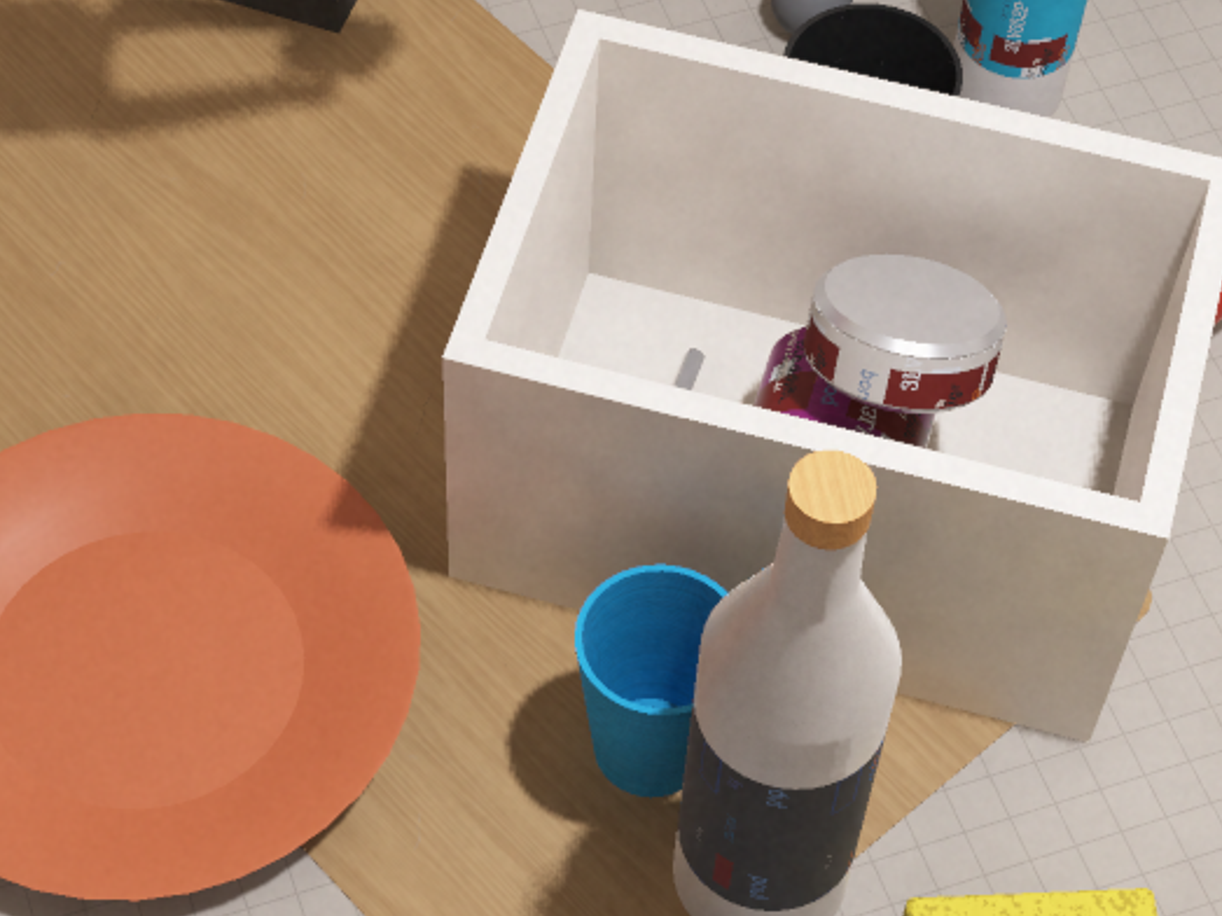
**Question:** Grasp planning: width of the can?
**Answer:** 3.2 inches.

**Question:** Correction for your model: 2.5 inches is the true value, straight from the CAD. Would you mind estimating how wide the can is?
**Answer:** 2.5 inches.

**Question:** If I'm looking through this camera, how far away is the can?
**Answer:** 35.6 inches.

